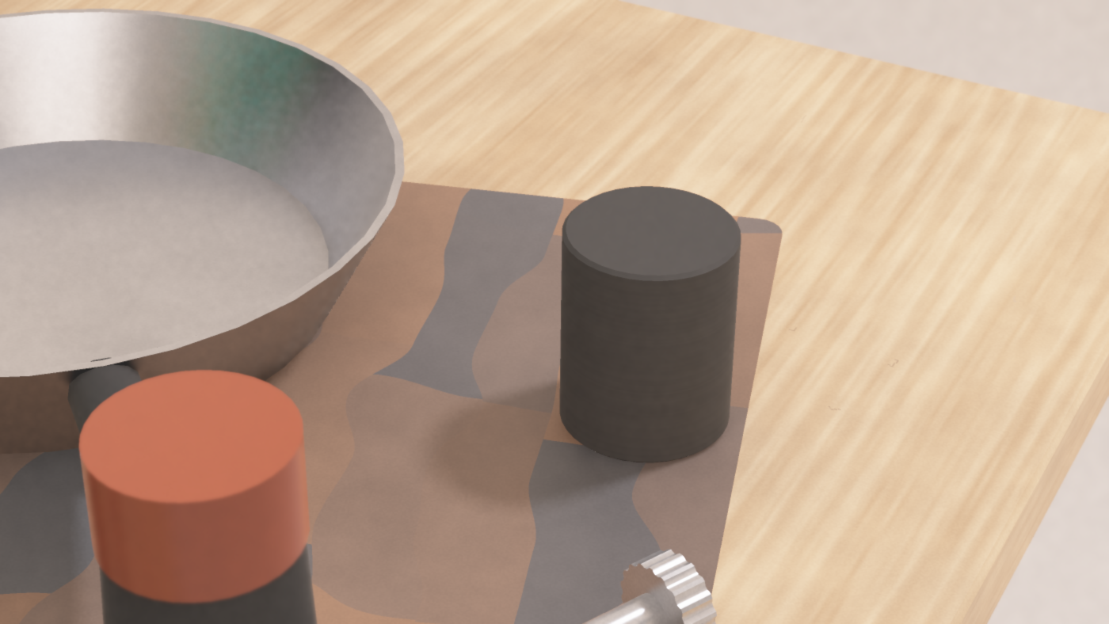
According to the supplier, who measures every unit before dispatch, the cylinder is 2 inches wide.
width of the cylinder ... 2 inches
